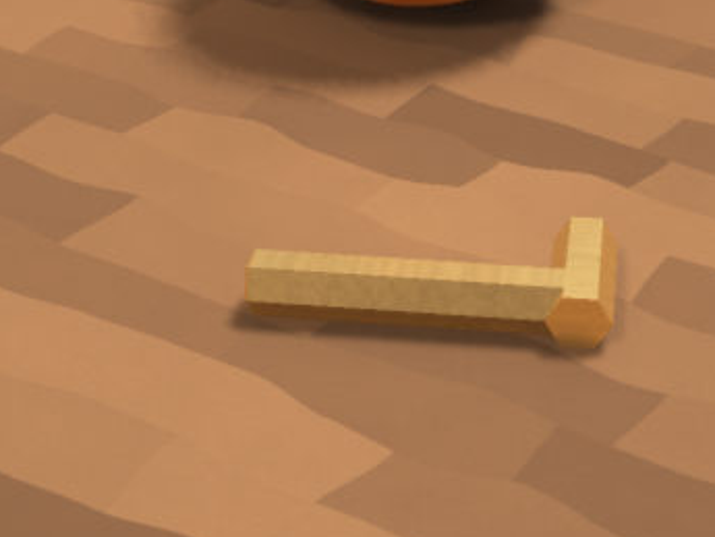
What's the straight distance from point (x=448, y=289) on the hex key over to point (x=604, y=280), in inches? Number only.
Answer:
0.8
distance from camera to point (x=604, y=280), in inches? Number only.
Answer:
8.4
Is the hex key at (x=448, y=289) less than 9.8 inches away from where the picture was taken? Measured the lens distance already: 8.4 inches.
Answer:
Yes
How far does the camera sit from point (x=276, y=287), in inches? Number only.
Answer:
8.5
